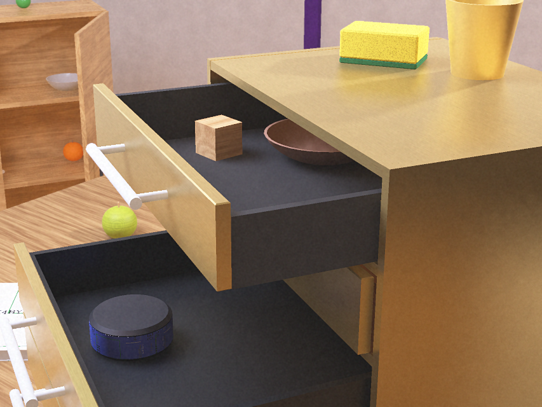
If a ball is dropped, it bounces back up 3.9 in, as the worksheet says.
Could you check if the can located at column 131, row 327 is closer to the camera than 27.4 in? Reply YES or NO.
NO
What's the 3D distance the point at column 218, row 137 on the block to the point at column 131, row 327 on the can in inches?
8.5 in
